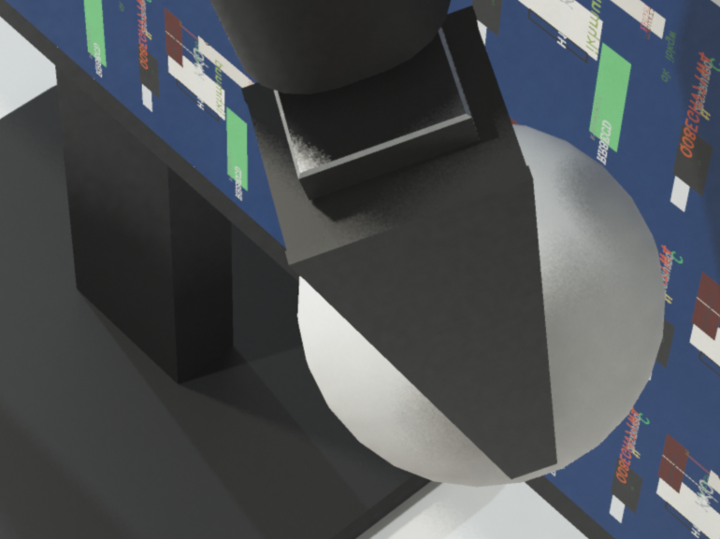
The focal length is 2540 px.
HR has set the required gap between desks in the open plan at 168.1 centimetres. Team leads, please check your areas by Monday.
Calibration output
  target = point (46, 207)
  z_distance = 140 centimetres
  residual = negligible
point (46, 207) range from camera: 140 centimetres
